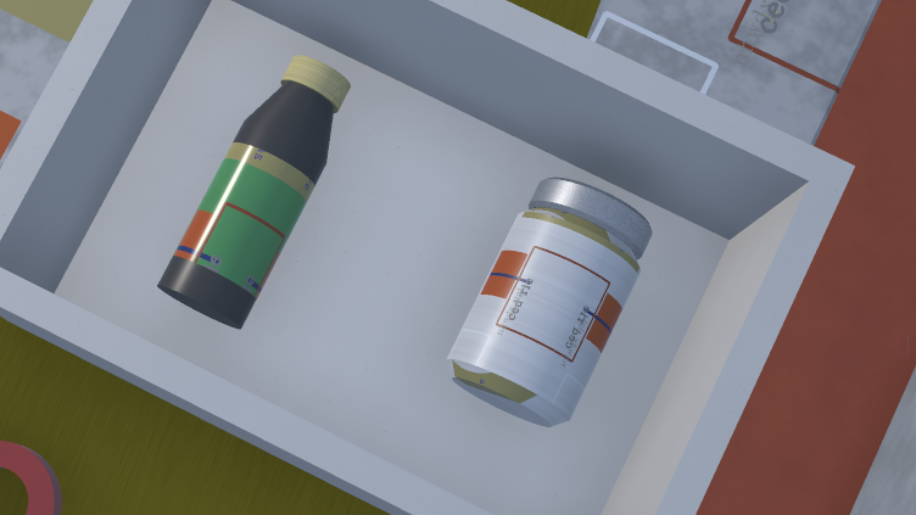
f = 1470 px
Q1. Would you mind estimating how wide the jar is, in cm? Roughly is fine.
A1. I'd estimate 6 centimetres.

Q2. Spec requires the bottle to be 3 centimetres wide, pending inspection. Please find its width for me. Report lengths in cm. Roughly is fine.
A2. The bottle: about 4 centimetres.

